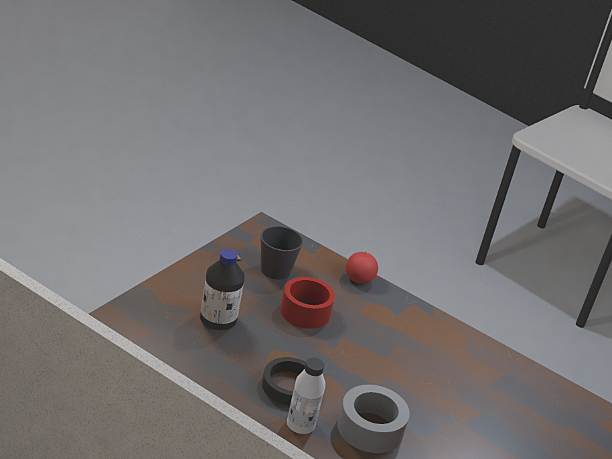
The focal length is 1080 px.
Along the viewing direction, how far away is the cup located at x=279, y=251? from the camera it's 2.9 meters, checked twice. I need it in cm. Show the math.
Depth = 290.0 cm (as stated)
There's nothing to calculate: the depth is 290.0 cm.
